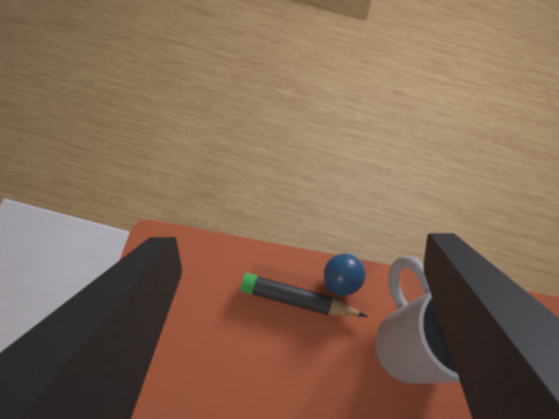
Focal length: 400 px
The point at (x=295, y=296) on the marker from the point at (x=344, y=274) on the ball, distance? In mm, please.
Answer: The distance is about 50 mm.
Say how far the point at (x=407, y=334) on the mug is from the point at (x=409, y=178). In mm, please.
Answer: About 1206 mm.
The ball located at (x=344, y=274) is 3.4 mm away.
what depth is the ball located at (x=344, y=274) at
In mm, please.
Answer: Roughly 357 mm. The 3.4 mm figure must have the wrong number or unit.
